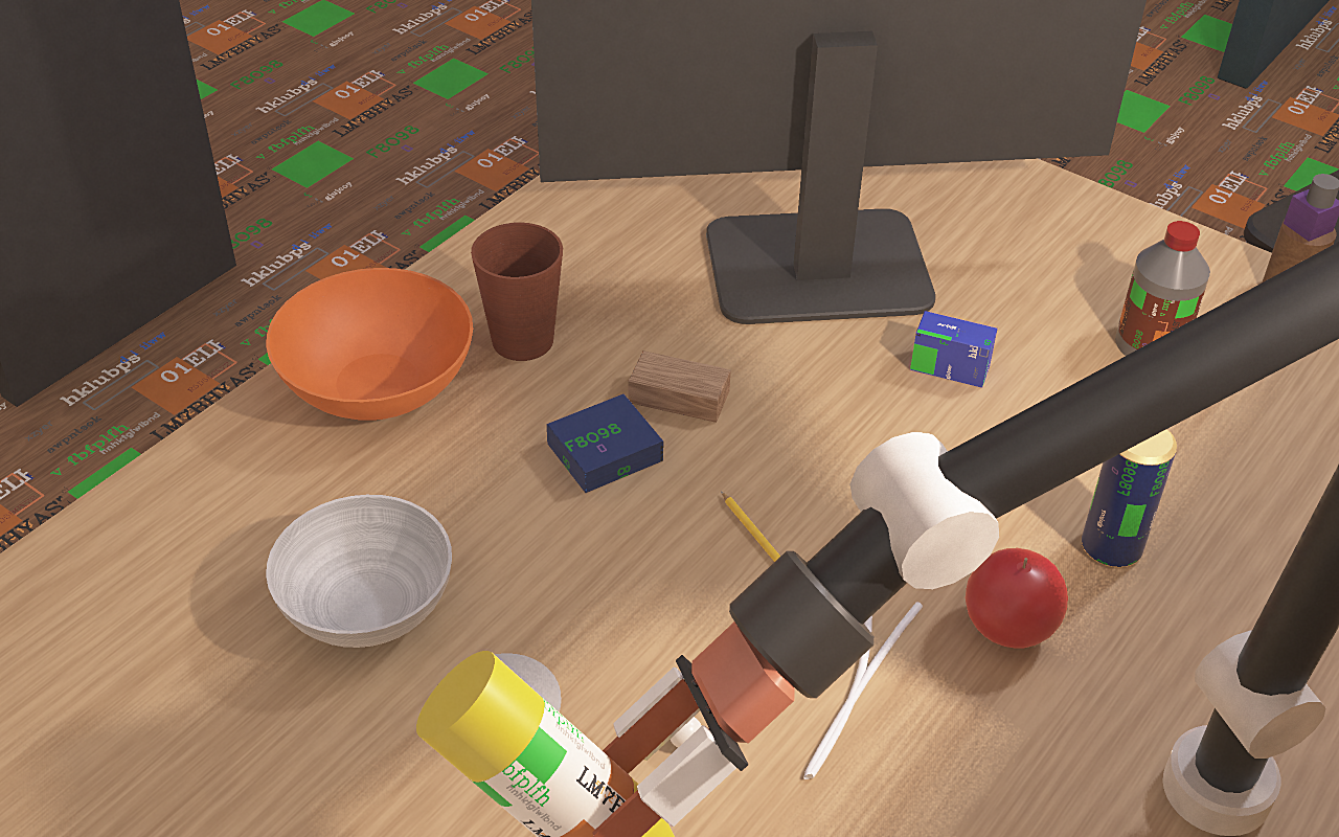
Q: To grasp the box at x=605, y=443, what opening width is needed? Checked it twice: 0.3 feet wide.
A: 0.3 feet
